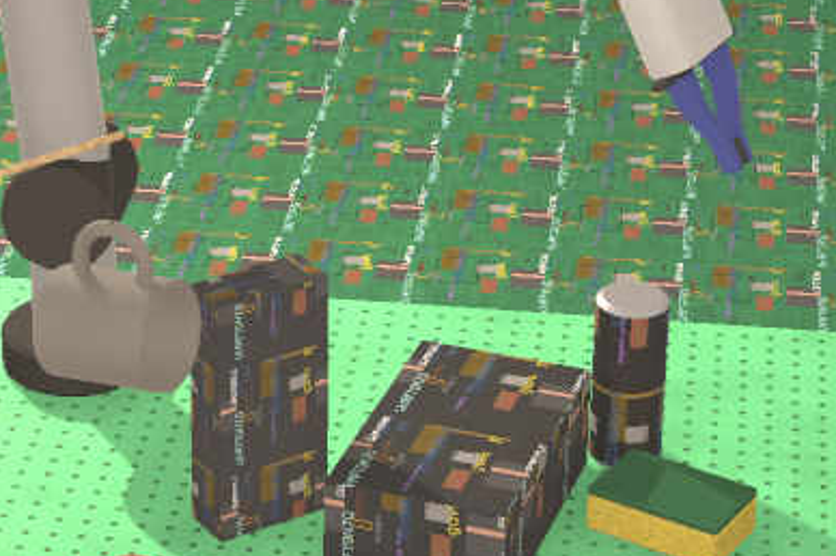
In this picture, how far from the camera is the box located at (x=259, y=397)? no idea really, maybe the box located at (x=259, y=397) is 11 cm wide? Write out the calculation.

Actual span ≈ 9.8 cm
Endpoints: (190, 398), (326, 398)
Span in pixels = 326 − 190 = 136 px
Focal length ≈ 3280 px
Distance = focal length × actual span / span in pixels = 3280 × 9.8 / 136 = 236.4 cm
